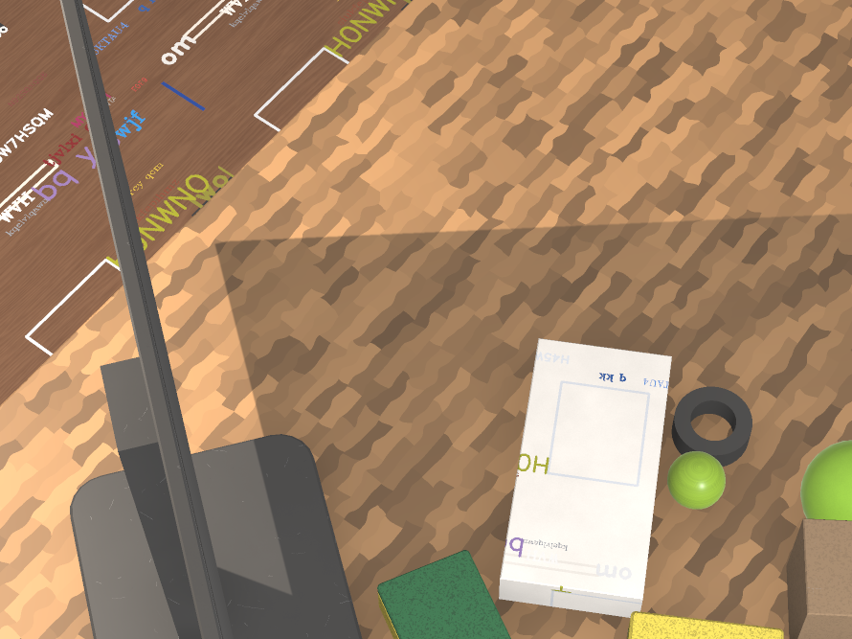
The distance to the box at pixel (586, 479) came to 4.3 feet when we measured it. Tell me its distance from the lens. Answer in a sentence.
It's 4.3 feet.
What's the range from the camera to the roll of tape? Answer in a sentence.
The camera is 4.5 feet from the roll of tape.
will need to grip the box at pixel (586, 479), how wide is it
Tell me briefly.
0.3 feet wide.
